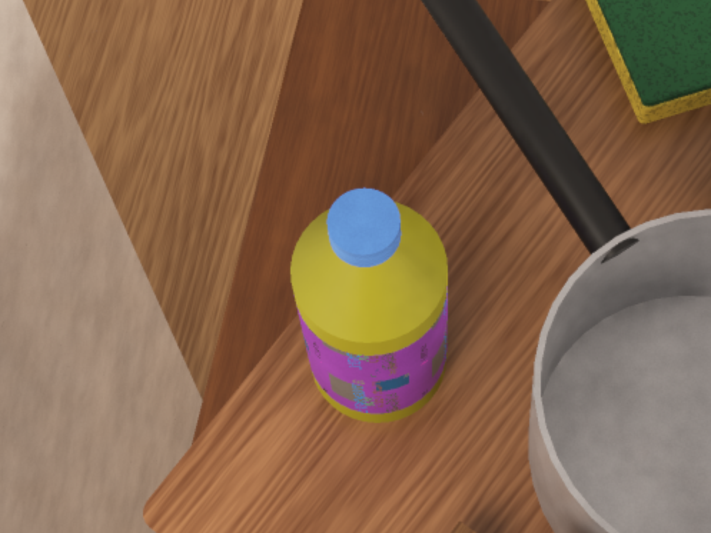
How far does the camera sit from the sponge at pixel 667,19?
Approximately 32.5 inches.
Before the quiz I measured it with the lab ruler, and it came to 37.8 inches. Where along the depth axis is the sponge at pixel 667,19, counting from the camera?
37.8 inches.
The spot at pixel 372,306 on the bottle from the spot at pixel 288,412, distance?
Approximately 6.4 inches.
